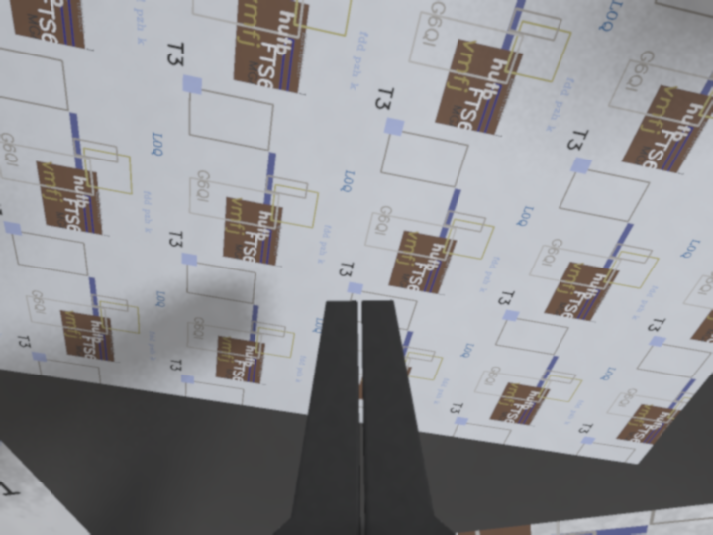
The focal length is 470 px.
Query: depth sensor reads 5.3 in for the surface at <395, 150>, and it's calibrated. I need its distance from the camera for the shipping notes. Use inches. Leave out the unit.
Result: 5.3
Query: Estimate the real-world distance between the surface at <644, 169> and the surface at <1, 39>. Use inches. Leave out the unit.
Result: 7
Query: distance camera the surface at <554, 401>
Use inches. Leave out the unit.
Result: 7.3
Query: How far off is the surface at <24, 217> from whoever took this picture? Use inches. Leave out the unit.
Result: 5.8
